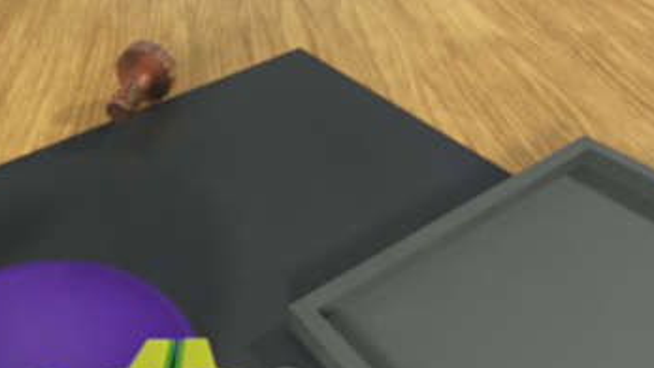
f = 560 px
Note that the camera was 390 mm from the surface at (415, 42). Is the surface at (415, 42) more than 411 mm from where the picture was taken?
no
